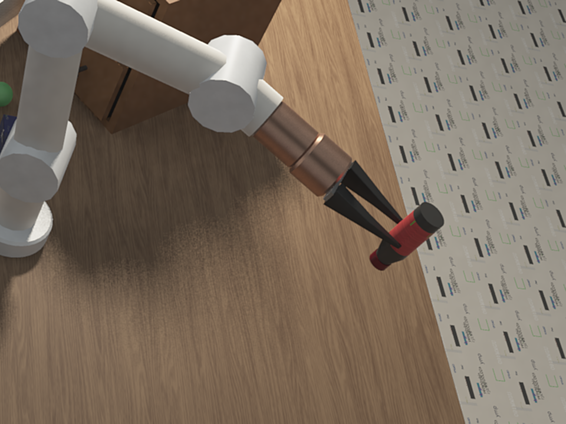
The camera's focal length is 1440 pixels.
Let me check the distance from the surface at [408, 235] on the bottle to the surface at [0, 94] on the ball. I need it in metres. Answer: Roughly 0.71 metres.
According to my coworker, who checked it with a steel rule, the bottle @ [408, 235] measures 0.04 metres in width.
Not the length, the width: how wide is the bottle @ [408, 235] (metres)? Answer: 0.04 metres.
